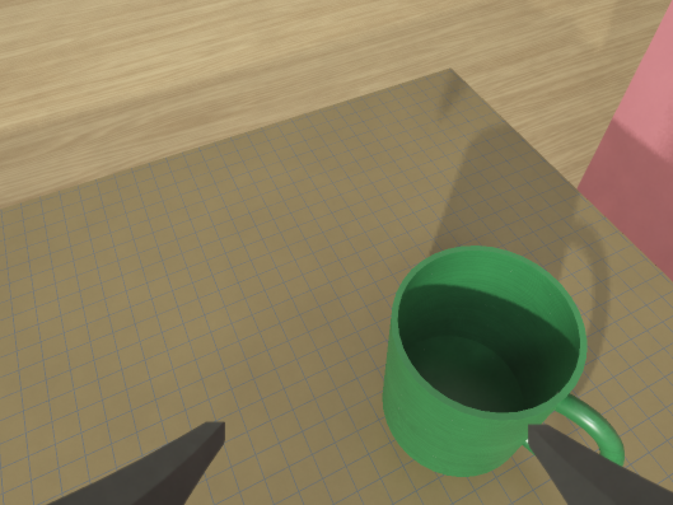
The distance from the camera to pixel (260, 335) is 13 inches.
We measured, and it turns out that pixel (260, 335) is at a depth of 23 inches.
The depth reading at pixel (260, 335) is 23 inches.
